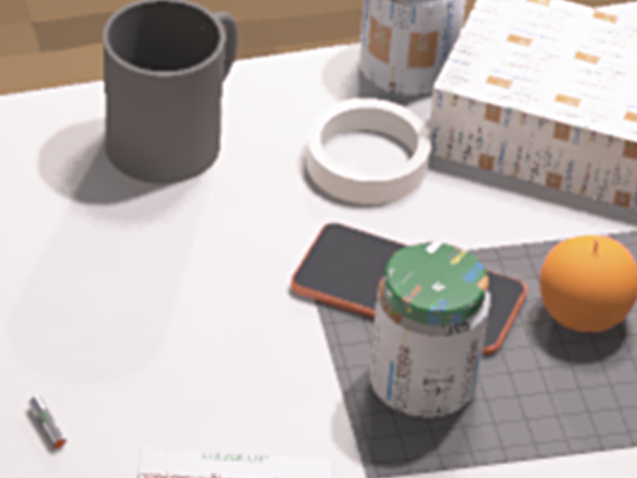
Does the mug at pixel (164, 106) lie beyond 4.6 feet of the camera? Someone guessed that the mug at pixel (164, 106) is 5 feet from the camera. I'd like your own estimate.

yep

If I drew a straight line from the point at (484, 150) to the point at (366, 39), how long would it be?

around 0.4 feet

